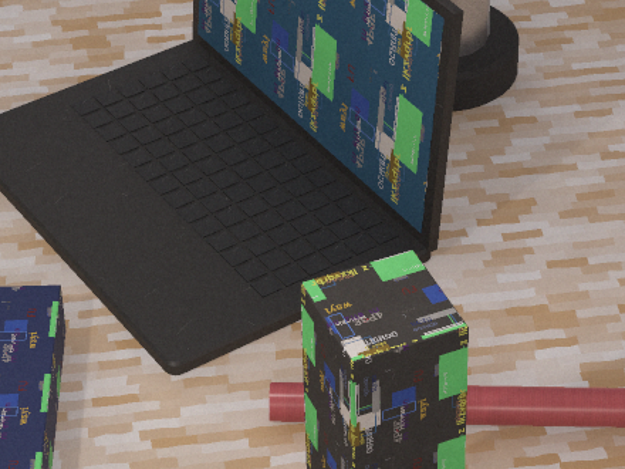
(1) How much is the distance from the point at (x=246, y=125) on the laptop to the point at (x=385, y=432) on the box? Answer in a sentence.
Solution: Taking depth into account, the point at (x=246, y=125) on the laptop and the point at (x=385, y=432) on the box are 0.48 metres apart.
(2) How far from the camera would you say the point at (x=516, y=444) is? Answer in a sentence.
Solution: The point at (x=516, y=444) has a depth from the camera of 1.43 metres.
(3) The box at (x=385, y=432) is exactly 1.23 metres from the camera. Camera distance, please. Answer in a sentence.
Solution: In camera coordinates, the box at (x=385, y=432) has a depth of 1.23 metres.
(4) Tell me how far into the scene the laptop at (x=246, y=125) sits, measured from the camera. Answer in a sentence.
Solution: The laptop at (x=246, y=125) sits 1.67 metres from the camera.
